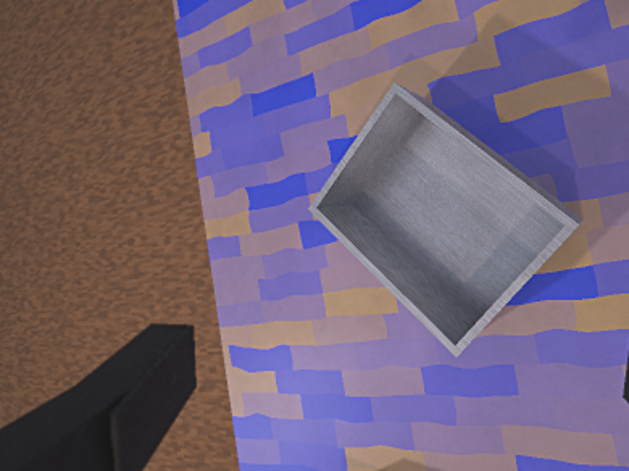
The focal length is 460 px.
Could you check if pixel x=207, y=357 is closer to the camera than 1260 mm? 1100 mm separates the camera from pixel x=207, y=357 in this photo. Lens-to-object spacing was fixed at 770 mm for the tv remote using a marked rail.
Yes.
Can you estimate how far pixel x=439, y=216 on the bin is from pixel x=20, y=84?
1590 mm.
